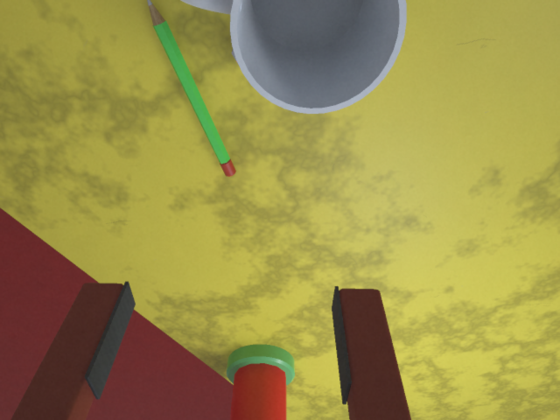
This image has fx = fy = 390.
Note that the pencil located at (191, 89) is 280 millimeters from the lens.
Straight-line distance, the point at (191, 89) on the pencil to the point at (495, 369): 538 millimeters.
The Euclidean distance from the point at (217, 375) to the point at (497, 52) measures 1805 millimeters.
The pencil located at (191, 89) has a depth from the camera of 280 millimeters.
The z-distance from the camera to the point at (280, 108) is 299 millimeters.
